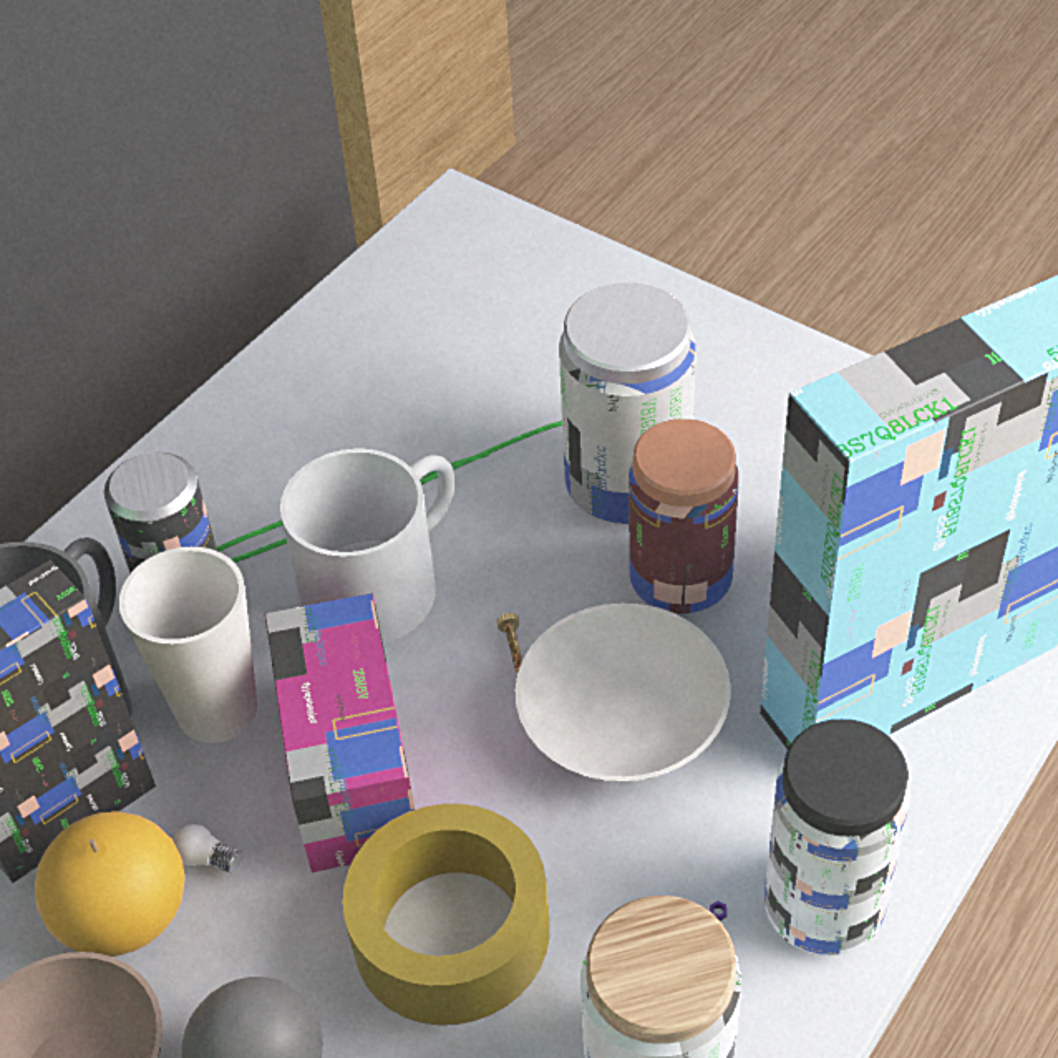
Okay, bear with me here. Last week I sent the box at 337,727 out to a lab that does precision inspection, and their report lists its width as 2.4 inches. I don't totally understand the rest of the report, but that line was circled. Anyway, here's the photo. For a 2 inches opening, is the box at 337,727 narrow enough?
No.

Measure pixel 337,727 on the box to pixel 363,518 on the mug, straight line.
Straight line: 7.8 inches.

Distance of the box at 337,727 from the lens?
The camera is 39.3 inches from the box at 337,727.

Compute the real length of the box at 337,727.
It's 5.5 inches long.

